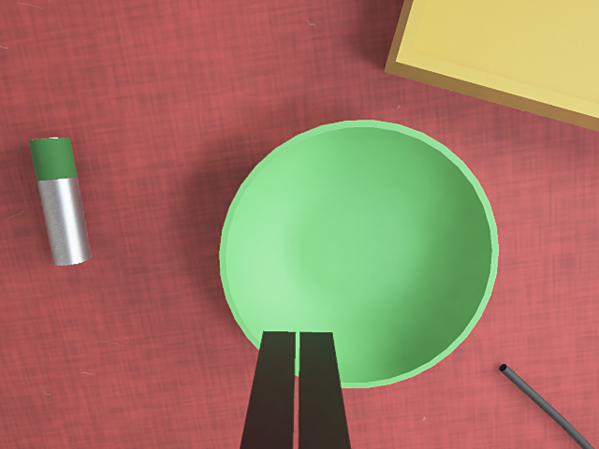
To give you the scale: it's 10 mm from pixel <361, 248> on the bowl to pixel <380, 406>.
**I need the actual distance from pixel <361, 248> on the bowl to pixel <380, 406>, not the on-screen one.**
Roughly 10.2 centimetres. The 10 mm figure must have the wrong number or unit.

